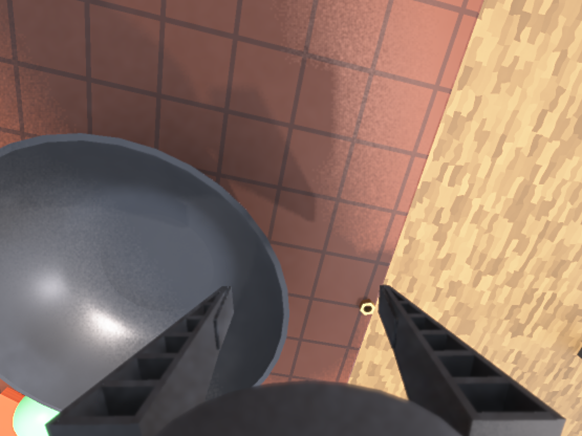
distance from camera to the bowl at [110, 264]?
21.5 centimeters
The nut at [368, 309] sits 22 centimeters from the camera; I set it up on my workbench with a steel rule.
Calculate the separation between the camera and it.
22 centimeters
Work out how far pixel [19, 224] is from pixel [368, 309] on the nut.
21.8 centimeters
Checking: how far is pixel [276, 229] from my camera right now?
20.3 centimeters
